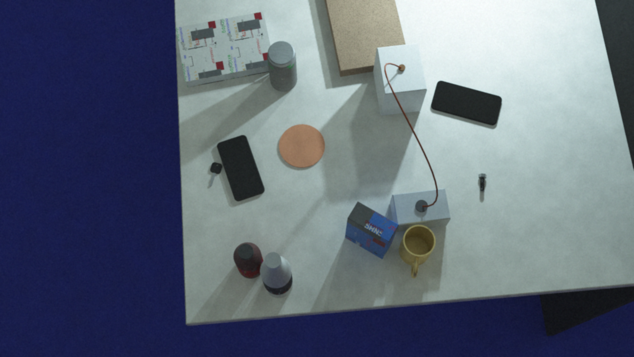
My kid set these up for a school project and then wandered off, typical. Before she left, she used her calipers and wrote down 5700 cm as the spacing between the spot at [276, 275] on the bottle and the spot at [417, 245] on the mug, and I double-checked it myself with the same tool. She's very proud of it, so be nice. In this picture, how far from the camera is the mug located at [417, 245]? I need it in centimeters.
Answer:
165 cm
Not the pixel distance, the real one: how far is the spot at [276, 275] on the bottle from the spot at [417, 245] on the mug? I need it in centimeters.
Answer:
I think there's been a mix-up: it looks like 35 cm, not 5700 cm.
